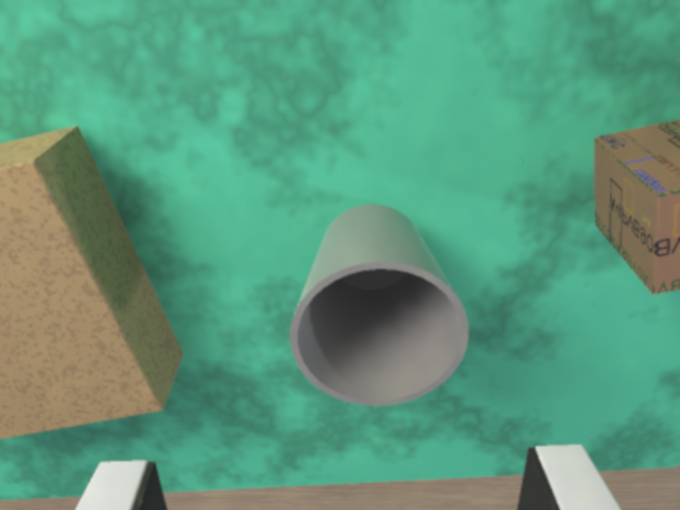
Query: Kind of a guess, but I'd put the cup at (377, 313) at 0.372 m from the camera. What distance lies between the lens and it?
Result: 0.301 m
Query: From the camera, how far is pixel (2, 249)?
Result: 0.255 m
